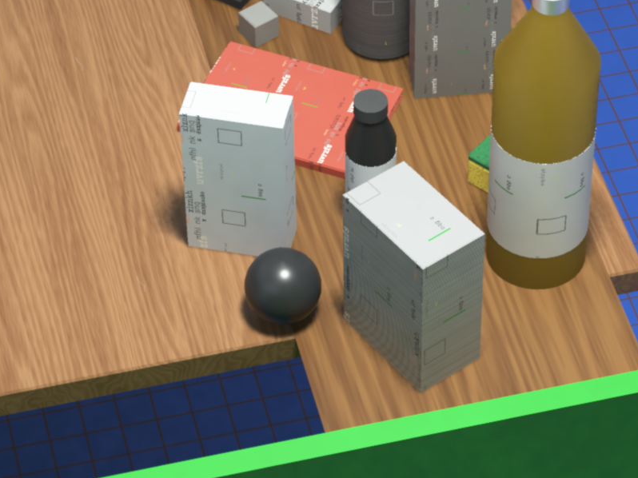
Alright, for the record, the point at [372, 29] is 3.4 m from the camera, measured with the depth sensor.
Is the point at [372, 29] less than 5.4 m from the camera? yes
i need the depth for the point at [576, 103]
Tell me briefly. Depth: 2.98 m.
